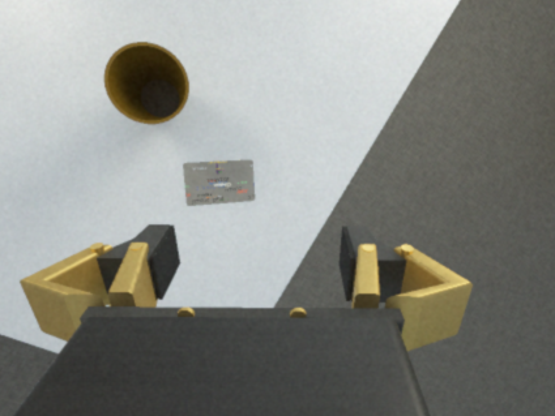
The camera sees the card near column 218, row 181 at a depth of 424 mm.
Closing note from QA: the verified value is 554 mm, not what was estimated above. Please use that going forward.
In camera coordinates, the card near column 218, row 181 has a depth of 554 mm.
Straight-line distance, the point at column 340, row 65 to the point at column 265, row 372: 557 mm.
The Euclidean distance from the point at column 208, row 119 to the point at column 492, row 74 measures 1745 mm.
